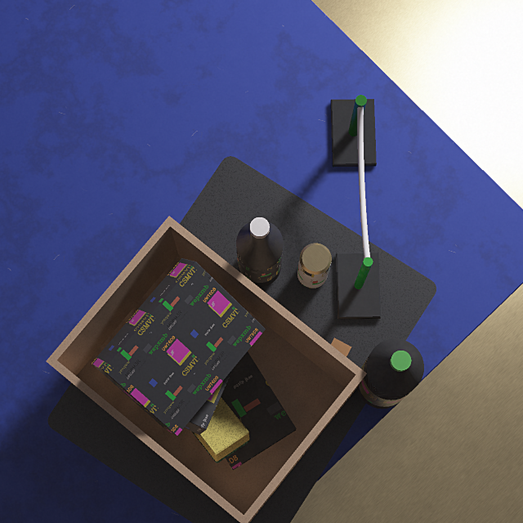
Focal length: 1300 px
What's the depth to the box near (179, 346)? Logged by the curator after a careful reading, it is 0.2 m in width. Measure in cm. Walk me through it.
True size = 20.0 cm, as given
Opposite edges: (133, 400), (226, 292)
Size in pixels = sqrt((226 - 133)^2 + (400 - 292)^2) = 143 px
Depth = focal length * true size / size in pixels = 1300 * 20.0 / 143 = 181.8 cm
